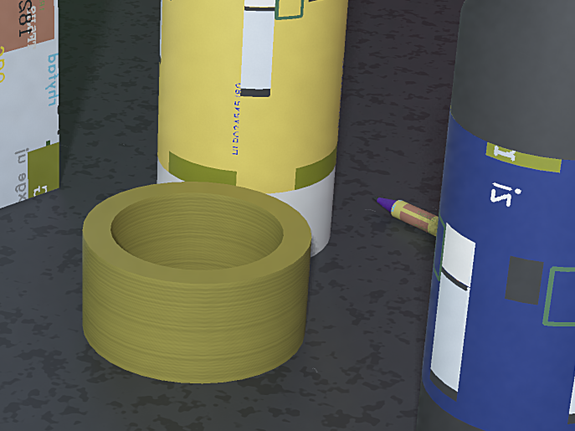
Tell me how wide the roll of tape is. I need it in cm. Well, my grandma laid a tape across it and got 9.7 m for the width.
It looks closer to 9.7 centimetres, so I'd double-check that 9.7 m.
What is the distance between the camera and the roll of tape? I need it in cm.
67.8 centimetres
